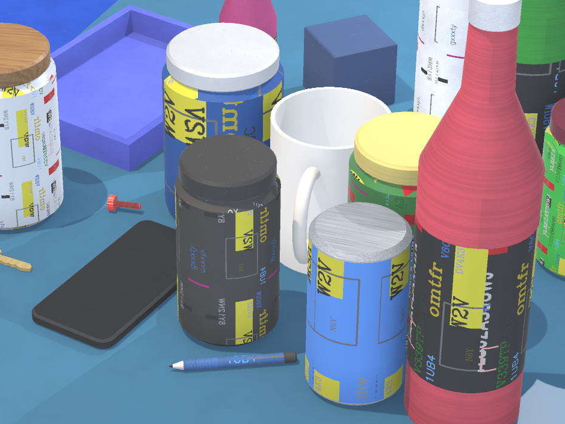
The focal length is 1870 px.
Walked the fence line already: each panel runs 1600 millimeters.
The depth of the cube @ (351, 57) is 1517 millimeters.
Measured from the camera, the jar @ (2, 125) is 1341 millimeters away.
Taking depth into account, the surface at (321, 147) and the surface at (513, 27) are 257 millimeters apart.
